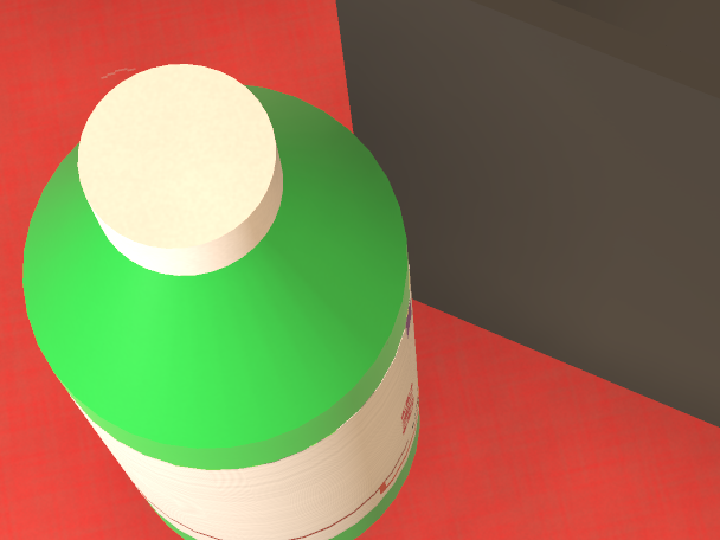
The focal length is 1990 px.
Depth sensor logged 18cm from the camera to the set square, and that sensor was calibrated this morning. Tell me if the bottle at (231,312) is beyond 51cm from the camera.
No.
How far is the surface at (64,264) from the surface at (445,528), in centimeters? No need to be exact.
15cm.
